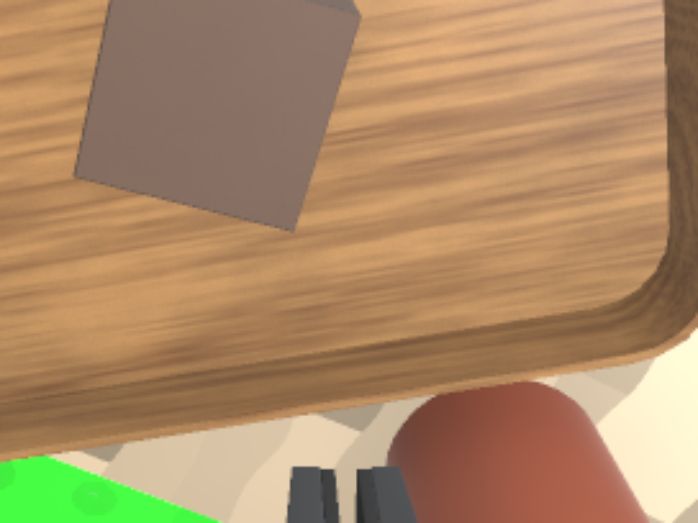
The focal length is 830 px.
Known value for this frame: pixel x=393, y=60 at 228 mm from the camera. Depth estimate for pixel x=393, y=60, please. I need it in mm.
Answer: 228 mm.
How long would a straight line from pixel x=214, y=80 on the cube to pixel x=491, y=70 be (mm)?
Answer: 91 mm.
